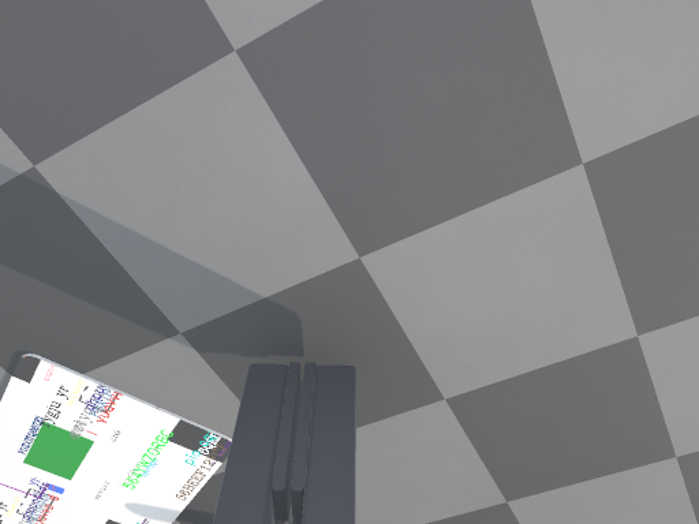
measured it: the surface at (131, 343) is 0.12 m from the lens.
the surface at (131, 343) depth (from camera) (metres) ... 0.12
